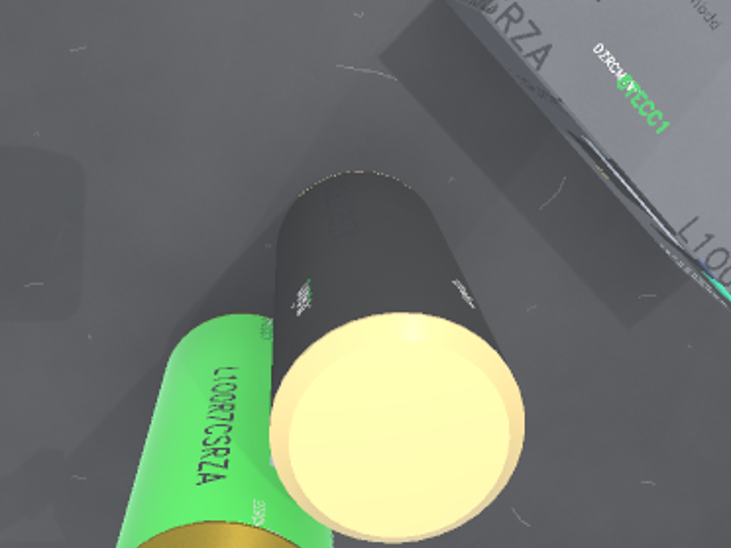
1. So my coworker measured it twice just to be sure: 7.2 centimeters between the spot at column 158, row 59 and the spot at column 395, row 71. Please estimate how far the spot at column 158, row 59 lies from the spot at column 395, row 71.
7.2 centimeters
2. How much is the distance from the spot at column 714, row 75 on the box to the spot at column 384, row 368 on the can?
About 11.3 centimeters
